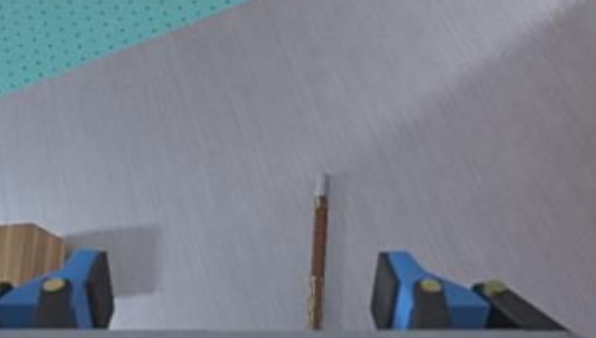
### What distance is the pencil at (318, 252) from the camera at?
Its depth is about 26.2 cm.

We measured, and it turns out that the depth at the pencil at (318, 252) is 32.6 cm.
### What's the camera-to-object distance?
According to the information above, 32.6 cm.

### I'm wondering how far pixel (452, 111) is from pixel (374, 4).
10.6 cm

